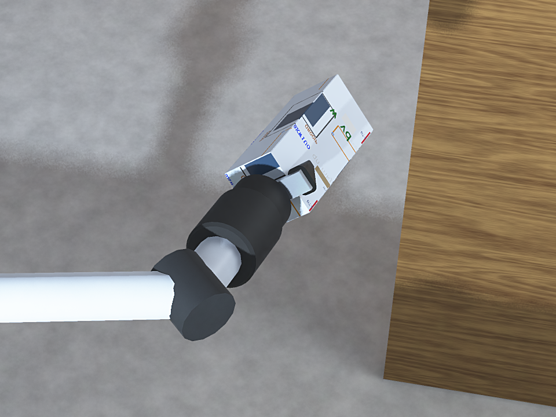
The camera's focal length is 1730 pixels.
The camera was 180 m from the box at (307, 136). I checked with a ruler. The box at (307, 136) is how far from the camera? 180 m can't be right. It looks like about 175 centimeters.
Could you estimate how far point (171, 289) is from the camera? 152 centimeters
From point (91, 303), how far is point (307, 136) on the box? 35 centimeters
